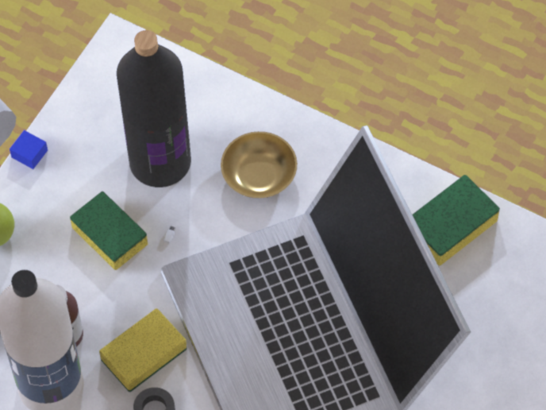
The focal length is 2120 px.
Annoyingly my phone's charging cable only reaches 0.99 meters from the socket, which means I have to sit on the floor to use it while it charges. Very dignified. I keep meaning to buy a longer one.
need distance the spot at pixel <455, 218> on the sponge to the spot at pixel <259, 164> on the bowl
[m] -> 0.29 meters.
